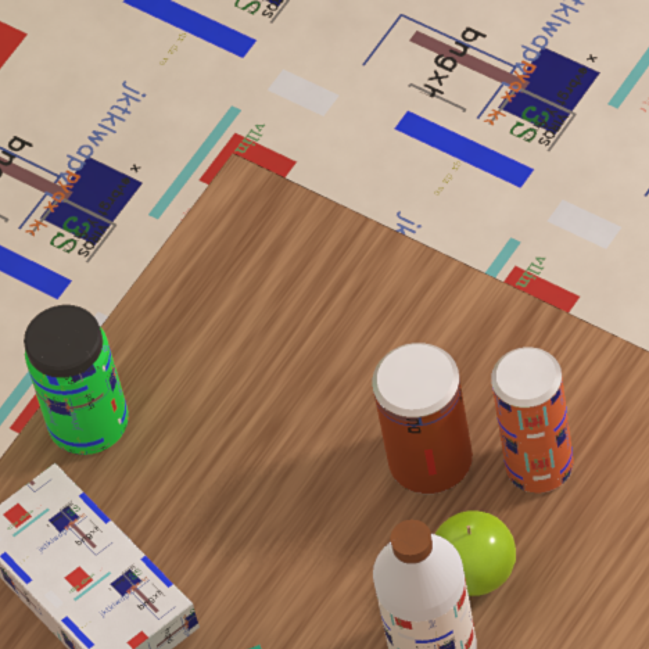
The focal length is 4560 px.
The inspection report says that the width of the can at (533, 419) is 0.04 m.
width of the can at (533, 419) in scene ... 0.04 m
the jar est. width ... 0.05 m
